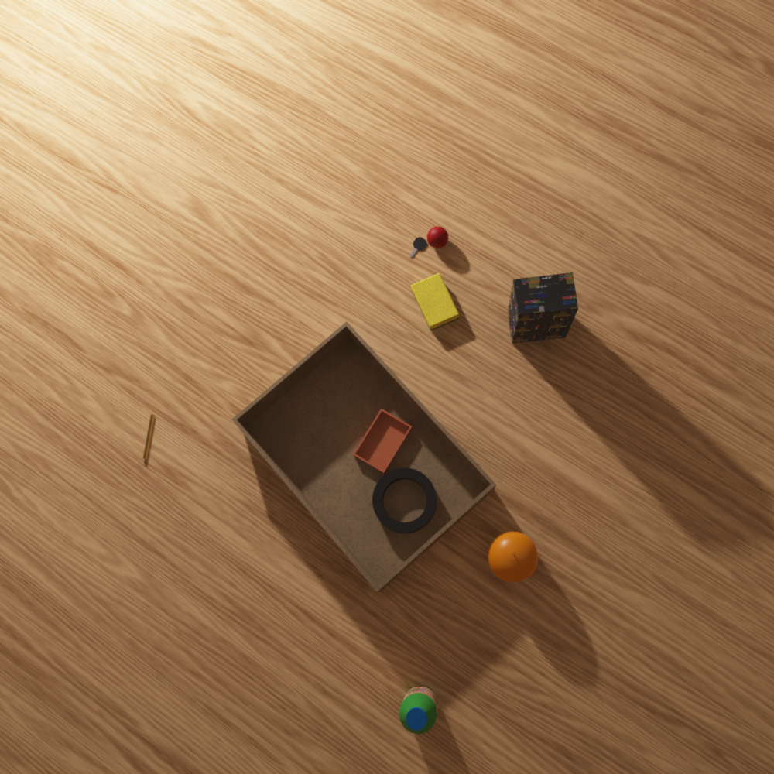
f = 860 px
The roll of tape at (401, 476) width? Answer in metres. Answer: 0.11 metres.
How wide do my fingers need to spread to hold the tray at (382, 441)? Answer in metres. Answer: 0.06 metres.
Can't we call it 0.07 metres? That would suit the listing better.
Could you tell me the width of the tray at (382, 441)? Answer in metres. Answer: 0.06 metres.
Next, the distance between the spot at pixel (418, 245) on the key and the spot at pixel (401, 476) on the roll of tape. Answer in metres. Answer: 0.43 metres.
